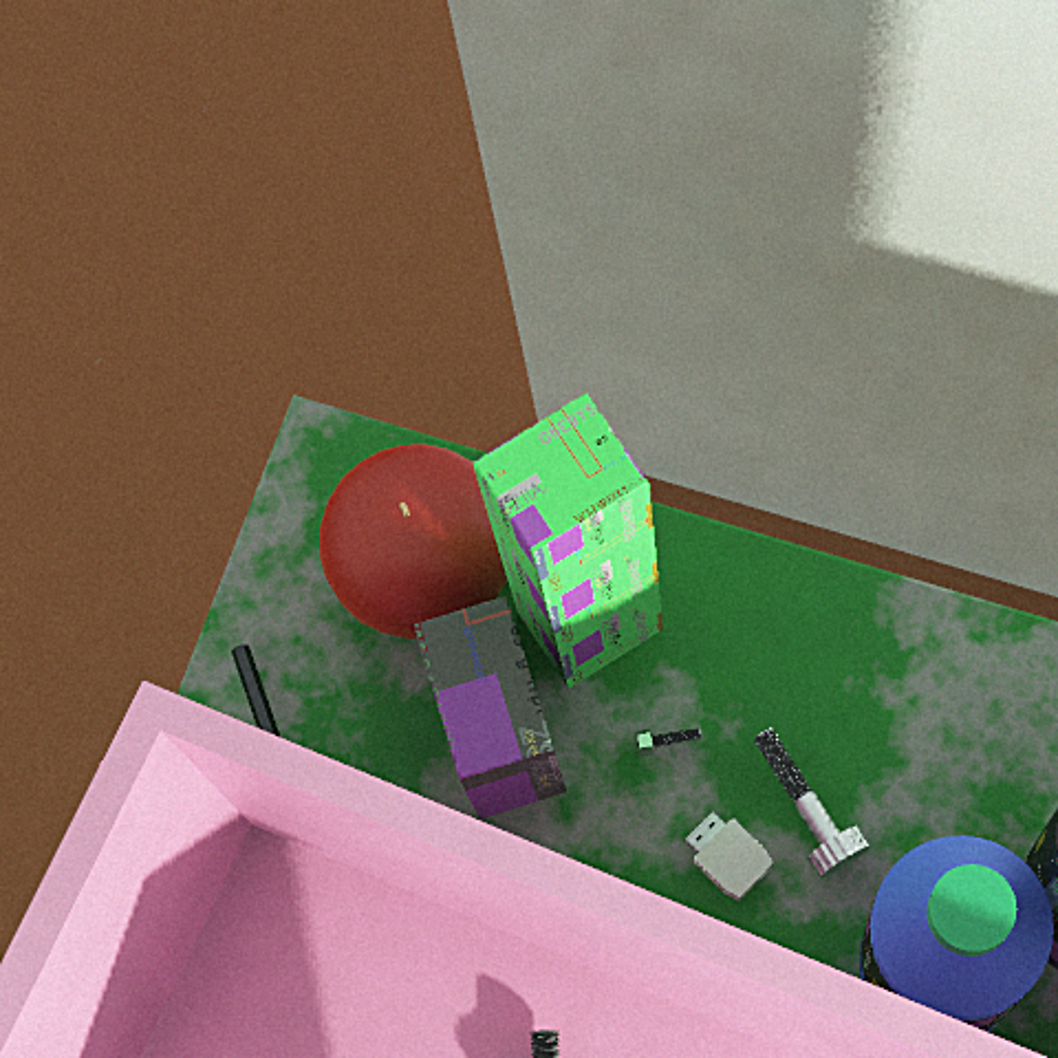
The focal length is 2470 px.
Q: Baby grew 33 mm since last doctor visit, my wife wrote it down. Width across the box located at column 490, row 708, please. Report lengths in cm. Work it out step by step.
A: Depth ≈ 93.0 cm
Edges: (444, 722), (534, 694)
Size in the image = sqrt((534 - 444)^2 + (722 - 694)^2) = 94 px
True size = depth * size in the image / focal length = 93.0 * 94 / 2470 = 3.5 cm
